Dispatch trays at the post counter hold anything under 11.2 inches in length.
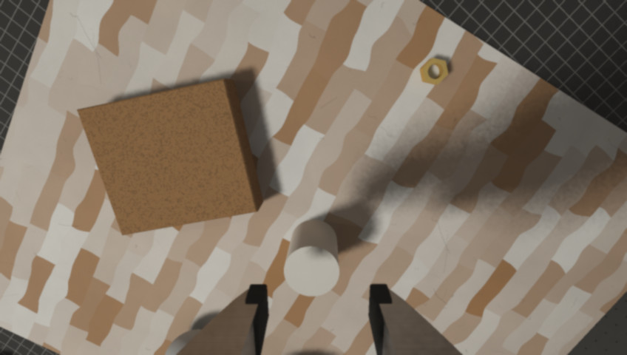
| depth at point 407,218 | 8.3 inches |
